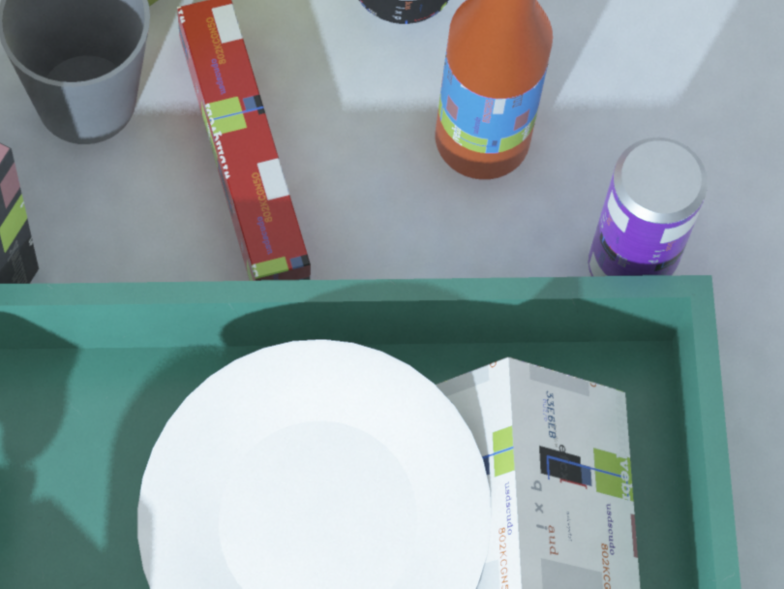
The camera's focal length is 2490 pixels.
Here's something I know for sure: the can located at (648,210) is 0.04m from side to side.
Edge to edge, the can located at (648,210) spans 0.04m.
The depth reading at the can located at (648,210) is 1.08m.
